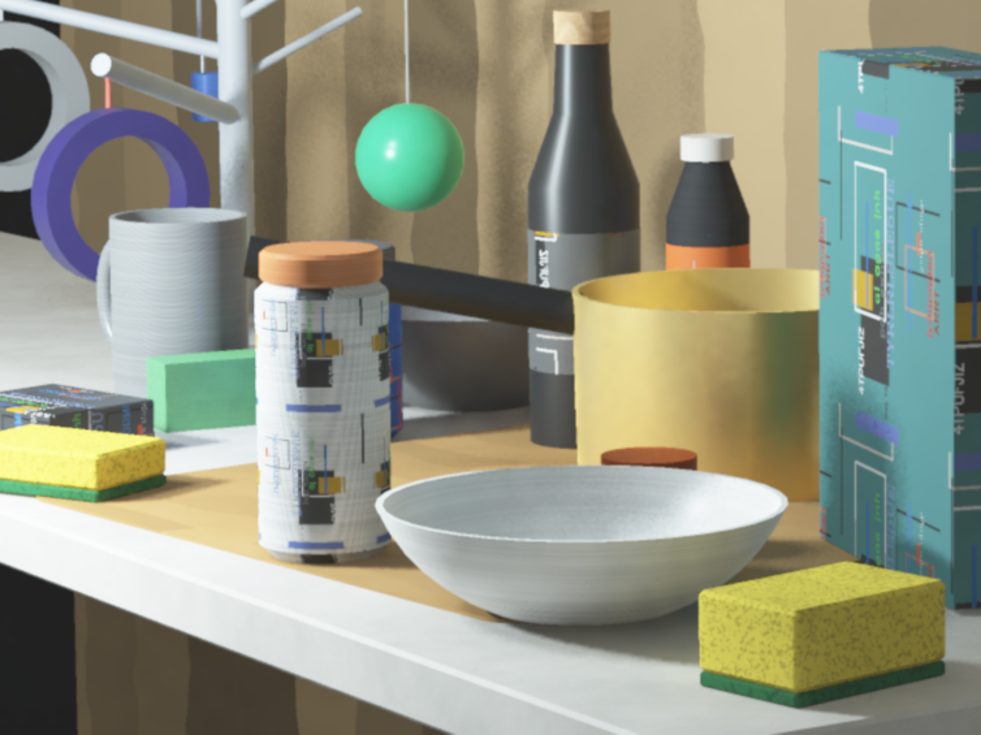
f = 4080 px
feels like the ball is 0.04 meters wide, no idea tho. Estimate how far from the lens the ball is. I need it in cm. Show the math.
True span ≈ 6.6 cm
Edges: (355, 157), (463, 157)
Apparent span = 463 − 355 = 108 px
Depth = focal length × true span / apparent span = 4080 × 6.6 / 108 = 249.3 cm
